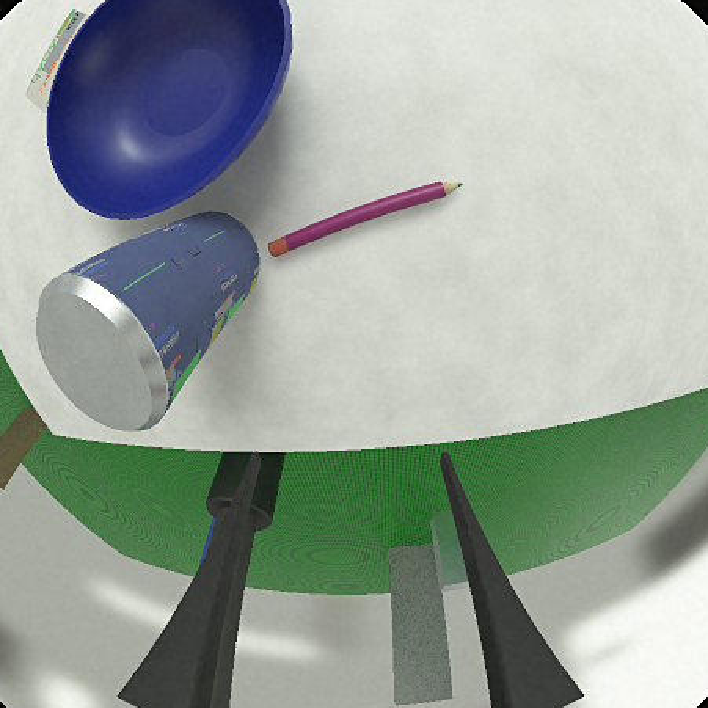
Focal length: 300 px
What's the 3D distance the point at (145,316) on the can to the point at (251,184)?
Approximately 118 mm.

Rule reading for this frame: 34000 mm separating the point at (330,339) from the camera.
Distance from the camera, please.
Roughly 211 mm. The 34000 mm figure must have the wrong number or unit.

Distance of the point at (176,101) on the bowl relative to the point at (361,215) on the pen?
Roughly 139 mm.

